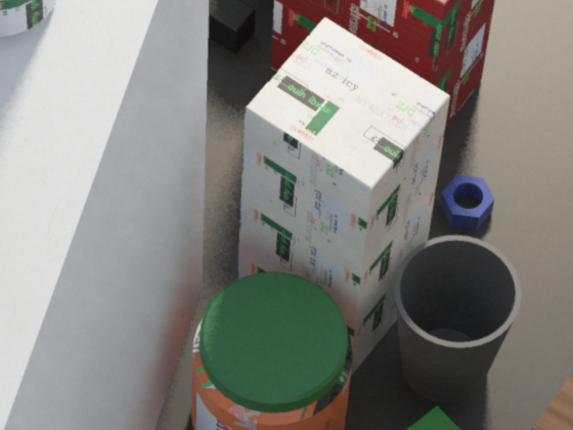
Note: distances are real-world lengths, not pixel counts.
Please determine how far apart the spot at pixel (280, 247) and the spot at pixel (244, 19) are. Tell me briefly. Just about 20 cm.
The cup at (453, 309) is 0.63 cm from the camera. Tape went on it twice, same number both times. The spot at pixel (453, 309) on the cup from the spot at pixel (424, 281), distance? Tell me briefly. ~4 cm
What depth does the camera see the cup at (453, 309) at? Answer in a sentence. That 0.63 cm doesn't fit this picture. I'd estimate 173 cm.
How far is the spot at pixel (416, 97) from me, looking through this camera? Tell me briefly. Looks like 157 cm.
